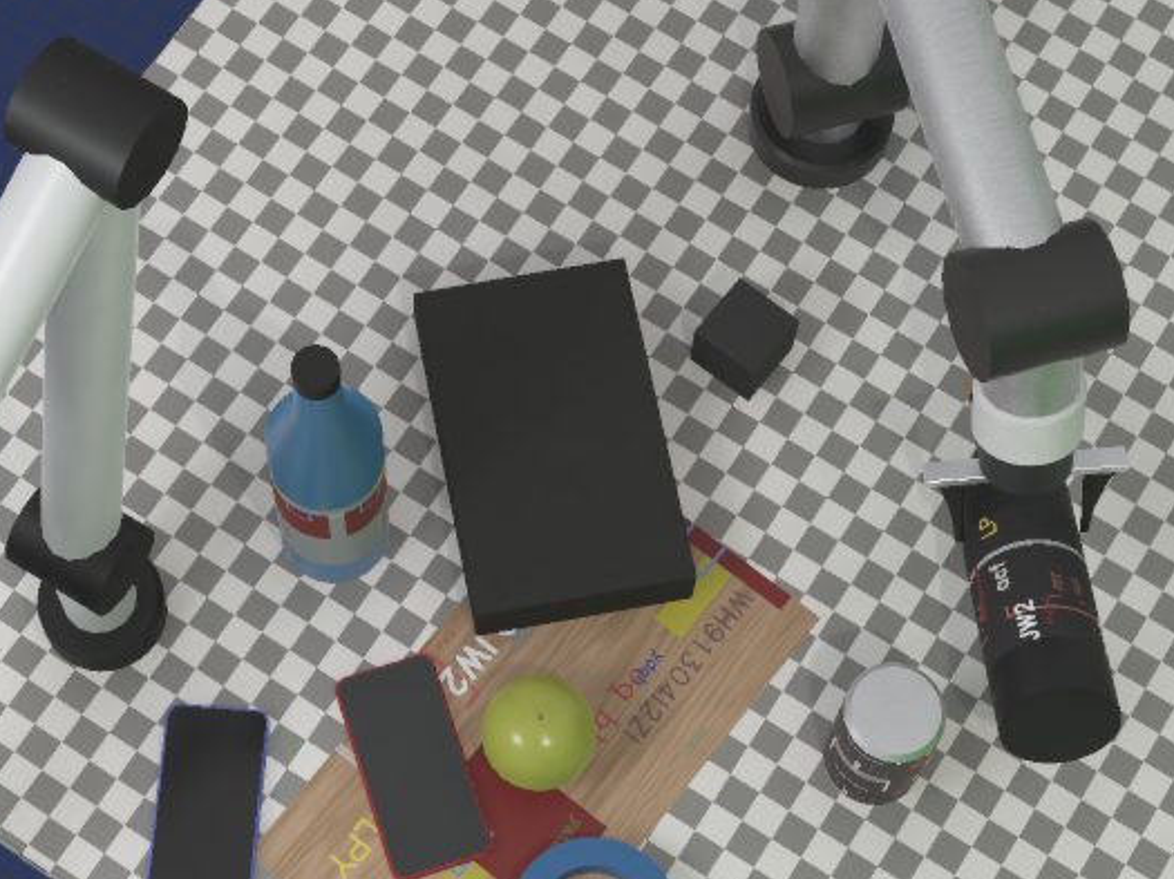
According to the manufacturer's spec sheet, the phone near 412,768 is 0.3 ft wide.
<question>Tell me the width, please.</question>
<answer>0.3 ft</answer>
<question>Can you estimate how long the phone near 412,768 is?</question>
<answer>0.6 ft</answer>
